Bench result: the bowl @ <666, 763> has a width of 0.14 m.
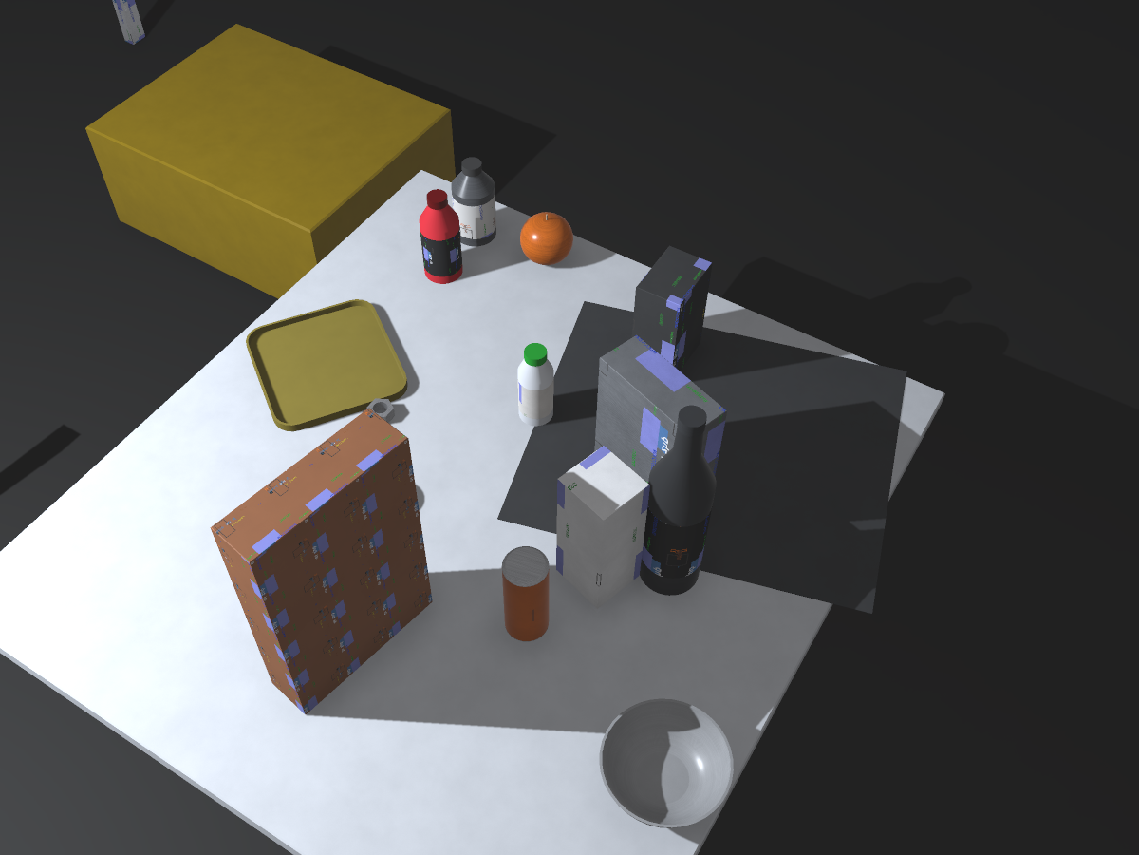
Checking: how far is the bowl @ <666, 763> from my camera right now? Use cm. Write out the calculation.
Actual span ≈ 14.0 cm (from the question)
Endpoints: (618, 715), (713, 810)
Span in the image = √((713 - 618)² + (810 - 715)²) = 134 px
Focal length ≈ 1160 px
Depth = focal length · actual span / span in the image = 1160 · 14.0 / 134 = 121.2 cm
